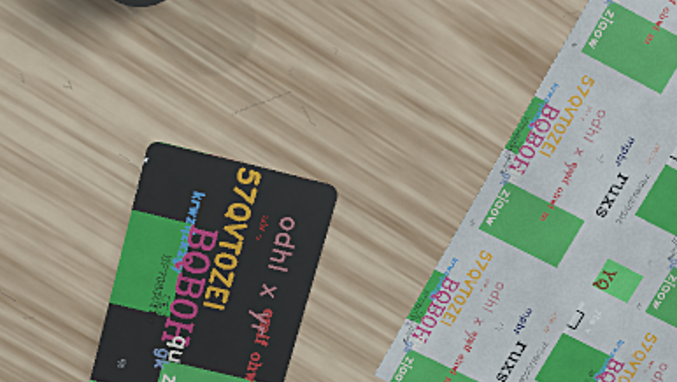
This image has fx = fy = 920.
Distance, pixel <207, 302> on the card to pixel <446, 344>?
Roughly 69 millimeters
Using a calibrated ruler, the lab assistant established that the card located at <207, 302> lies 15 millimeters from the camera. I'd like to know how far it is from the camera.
15 millimeters can't be right. It looks like about 258 millimeters.
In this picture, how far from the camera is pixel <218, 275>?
Roughly 257 millimeters
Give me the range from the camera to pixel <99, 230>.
Roughly 250 millimeters
